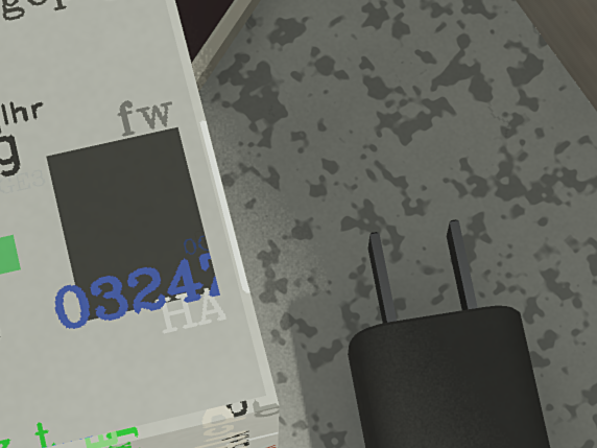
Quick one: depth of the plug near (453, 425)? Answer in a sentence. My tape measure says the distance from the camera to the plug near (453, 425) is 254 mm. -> Relative to the camera, the plug near (453, 425) sits at a depth of 254 mm.
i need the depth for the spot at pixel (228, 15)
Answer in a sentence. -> The z-distance from the camera to the spot at pixel (228, 15) is 282 mm.
